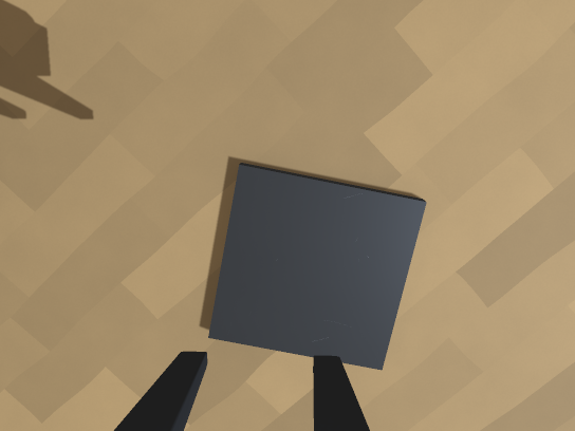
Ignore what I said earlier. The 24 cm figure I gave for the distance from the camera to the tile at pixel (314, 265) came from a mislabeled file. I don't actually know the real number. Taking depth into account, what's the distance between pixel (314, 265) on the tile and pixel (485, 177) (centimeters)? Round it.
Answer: Around 9 cm.
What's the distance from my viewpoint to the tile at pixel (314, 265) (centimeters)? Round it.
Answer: Around 23 cm.
